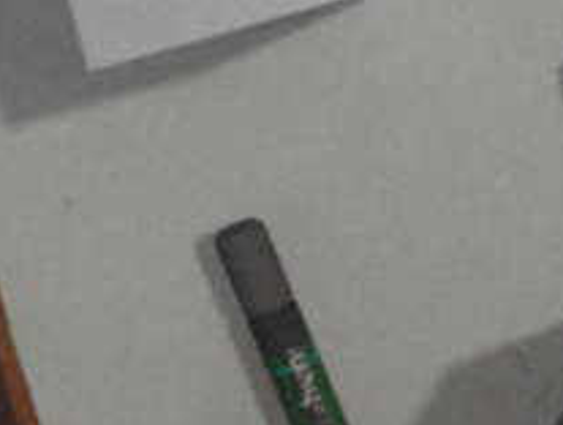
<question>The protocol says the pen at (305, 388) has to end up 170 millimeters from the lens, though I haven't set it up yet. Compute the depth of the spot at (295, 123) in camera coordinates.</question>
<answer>Its depth is about 136 millimeters.</answer>
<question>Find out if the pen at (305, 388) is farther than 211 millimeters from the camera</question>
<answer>nope</answer>
